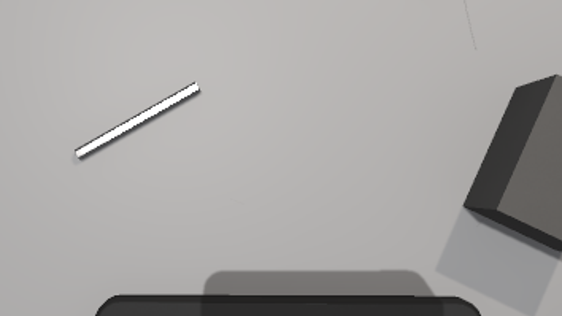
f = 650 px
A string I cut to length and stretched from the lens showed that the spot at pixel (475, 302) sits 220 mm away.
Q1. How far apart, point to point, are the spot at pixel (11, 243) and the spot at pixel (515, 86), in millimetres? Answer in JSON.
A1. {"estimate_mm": 174}

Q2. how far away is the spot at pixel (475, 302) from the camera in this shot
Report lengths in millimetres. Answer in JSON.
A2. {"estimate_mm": 220}

